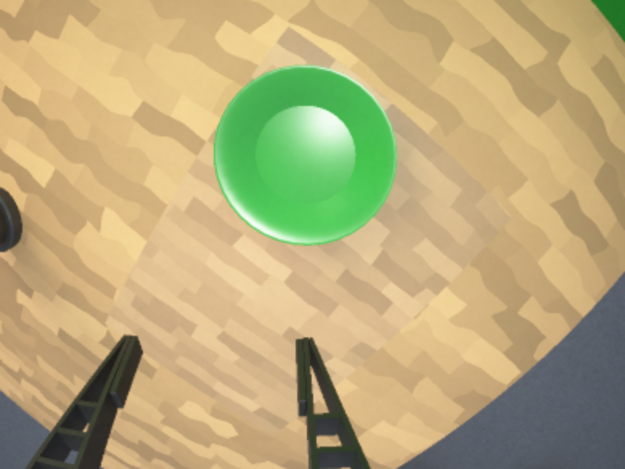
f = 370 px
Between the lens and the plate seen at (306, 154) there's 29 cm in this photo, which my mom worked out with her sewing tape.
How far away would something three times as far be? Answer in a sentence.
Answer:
That would be 87 cm.
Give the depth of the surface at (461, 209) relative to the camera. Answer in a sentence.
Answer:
It's 29.8 cm away.
